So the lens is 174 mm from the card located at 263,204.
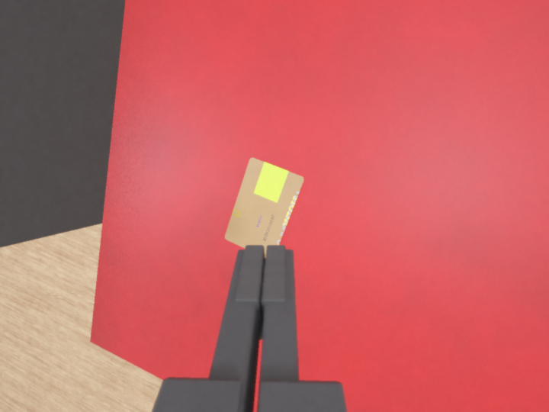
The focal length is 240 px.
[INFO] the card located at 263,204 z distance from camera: 174 mm
